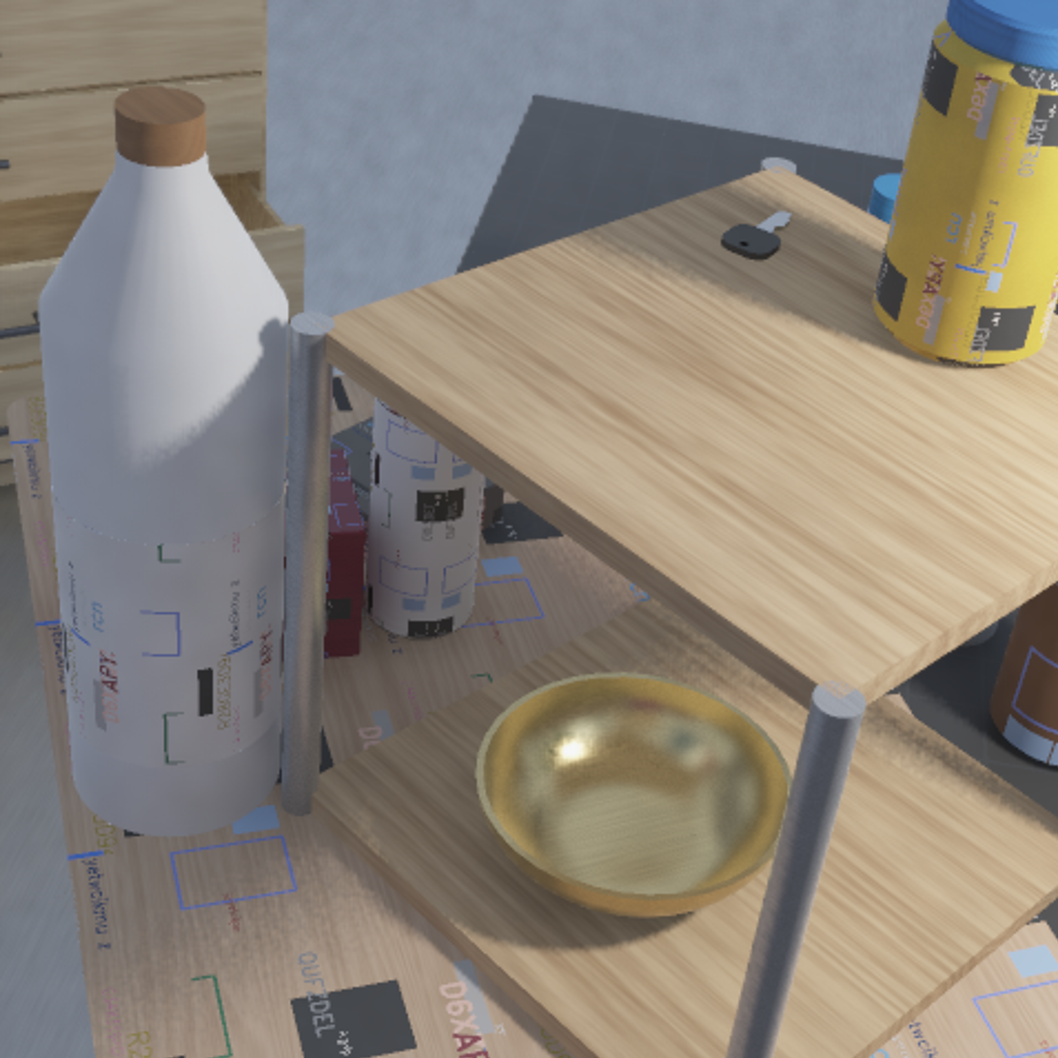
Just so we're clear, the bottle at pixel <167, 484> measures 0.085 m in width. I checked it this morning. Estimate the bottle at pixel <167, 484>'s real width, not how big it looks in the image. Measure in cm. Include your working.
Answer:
Real size = 8.5 cm (from the question)
So the width is 8.5 cm.
